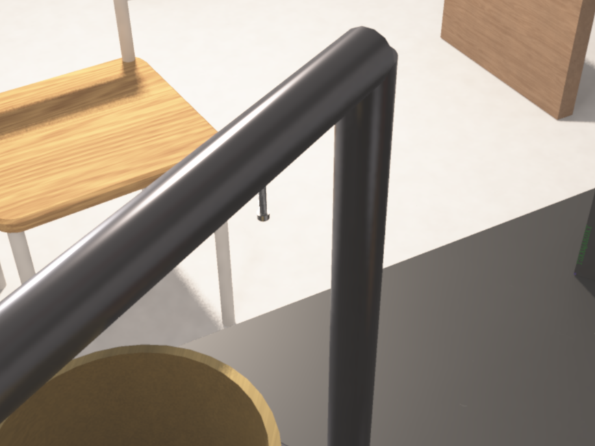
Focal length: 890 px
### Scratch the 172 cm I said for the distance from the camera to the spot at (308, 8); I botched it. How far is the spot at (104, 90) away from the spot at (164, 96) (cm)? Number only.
12

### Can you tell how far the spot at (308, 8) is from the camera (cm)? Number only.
308

